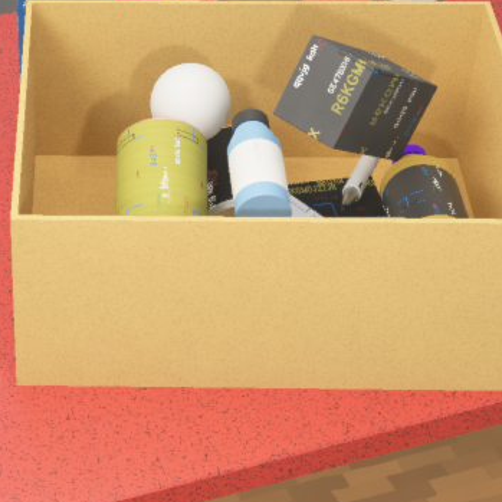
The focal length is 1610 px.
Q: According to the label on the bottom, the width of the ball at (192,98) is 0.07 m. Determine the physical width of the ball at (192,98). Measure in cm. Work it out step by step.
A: Actual span = 7.0 cm (from the question)
Answer: 7.0 cm
